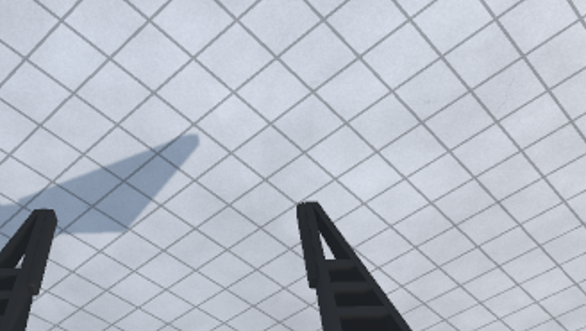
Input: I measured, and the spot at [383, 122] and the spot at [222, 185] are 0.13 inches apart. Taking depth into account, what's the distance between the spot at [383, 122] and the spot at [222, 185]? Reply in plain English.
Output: It looks closer to 2.3 inches, so I'd double-check that 0.13 inches.
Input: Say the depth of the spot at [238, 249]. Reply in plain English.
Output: About 8.7 inches from the camera.
